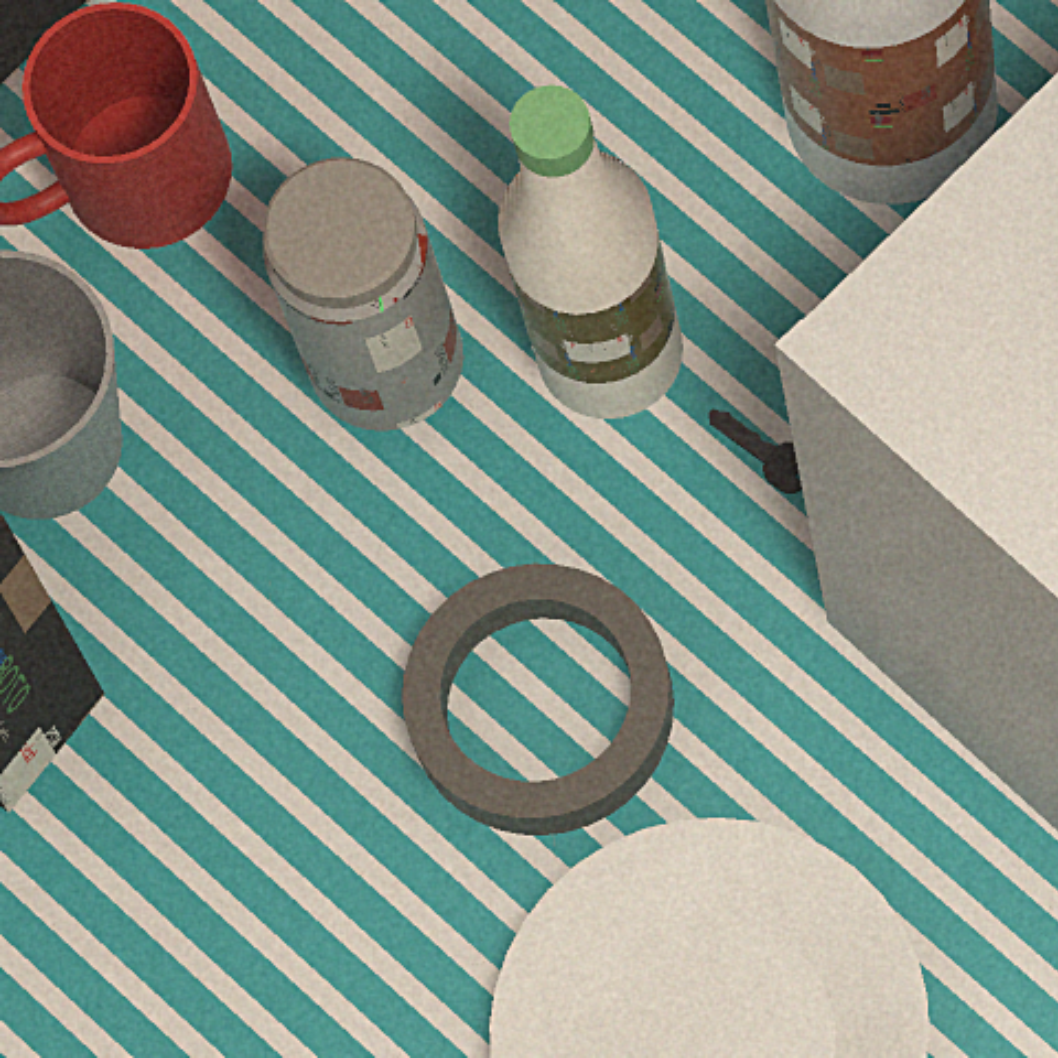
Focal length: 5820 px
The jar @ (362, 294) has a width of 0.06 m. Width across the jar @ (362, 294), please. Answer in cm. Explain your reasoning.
True span = 6.0 cm (from the question)
There's nothing to calculate: the width is 6.0 cm.
